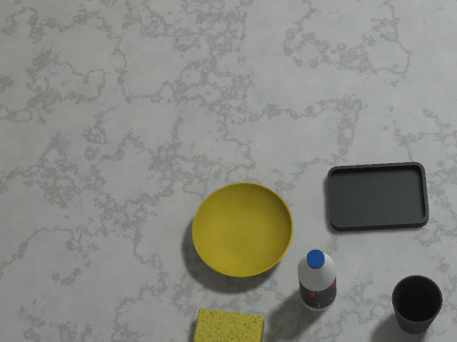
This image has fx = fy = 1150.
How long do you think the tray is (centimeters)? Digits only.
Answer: 18
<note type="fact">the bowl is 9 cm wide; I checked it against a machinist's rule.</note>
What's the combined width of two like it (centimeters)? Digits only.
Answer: 18
